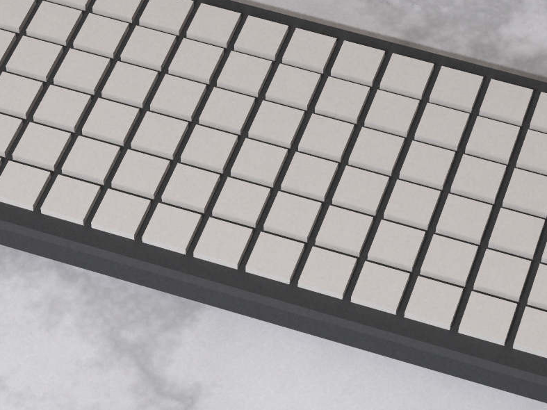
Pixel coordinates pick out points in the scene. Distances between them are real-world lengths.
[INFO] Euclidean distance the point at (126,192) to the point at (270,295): 6.8 cm
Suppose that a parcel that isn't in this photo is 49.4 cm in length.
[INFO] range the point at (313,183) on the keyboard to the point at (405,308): 6 cm
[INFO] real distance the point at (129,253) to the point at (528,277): 13.8 cm
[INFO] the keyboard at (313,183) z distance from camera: 73.9 cm
